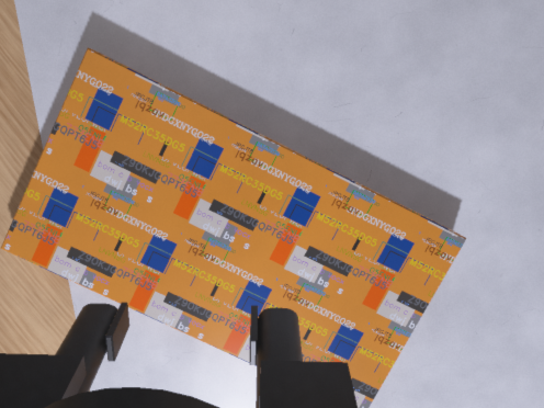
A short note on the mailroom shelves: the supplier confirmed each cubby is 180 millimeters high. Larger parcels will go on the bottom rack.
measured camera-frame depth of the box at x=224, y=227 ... 285 millimeters
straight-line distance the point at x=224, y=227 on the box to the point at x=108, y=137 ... 80 millimeters
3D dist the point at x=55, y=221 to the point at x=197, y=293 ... 89 millimeters
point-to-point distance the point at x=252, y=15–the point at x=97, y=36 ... 88 millimeters
